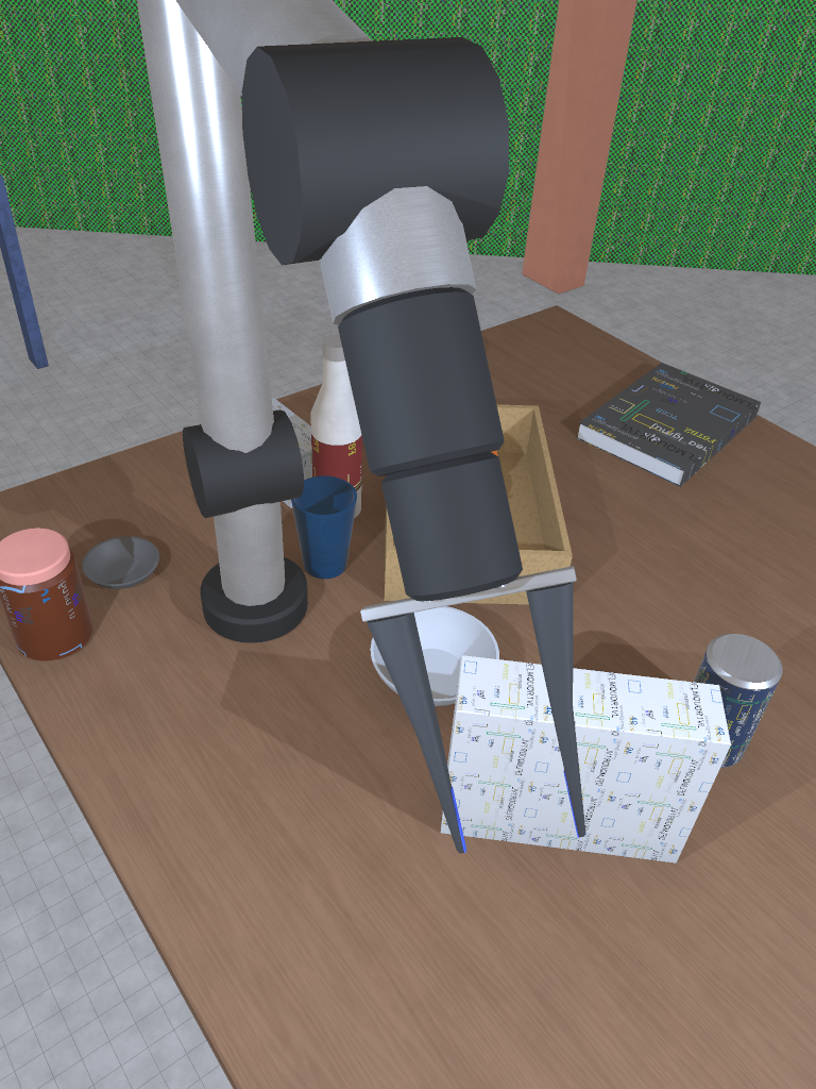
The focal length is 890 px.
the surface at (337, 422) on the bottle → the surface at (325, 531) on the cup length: 13 centimeters
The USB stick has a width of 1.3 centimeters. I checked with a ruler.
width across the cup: 6 centimeters
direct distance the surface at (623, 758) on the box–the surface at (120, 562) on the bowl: 61 centimeters
